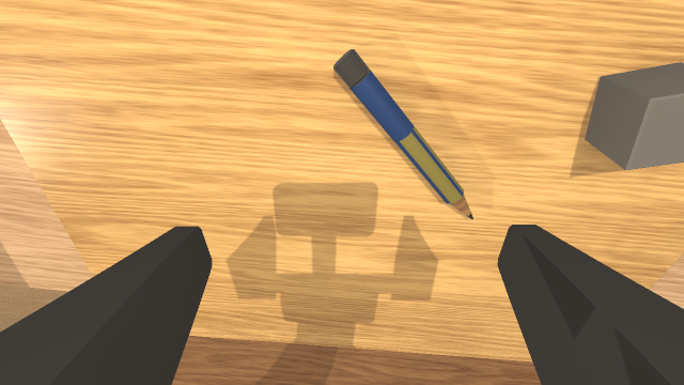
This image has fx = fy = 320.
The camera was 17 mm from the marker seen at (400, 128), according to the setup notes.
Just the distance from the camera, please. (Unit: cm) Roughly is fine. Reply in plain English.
About 17 cm, going by the photo. Is 17 mm a typo?
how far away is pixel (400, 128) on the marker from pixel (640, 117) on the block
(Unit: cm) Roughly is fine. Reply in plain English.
roughly 10 cm
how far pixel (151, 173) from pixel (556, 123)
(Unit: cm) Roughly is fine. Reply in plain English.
It's about 25 cm.
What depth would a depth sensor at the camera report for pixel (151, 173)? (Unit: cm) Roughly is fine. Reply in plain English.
Roughly 21 cm from the viewpoint.
